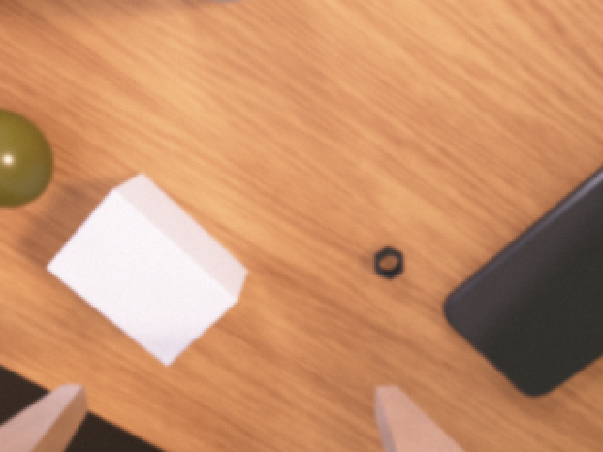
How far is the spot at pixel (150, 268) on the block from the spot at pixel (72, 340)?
approx. 8.7 cm
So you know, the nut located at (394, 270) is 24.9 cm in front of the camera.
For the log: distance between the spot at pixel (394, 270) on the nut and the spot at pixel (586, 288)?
approx. 9.1 cm
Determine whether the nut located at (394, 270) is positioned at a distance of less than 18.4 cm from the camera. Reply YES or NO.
NO
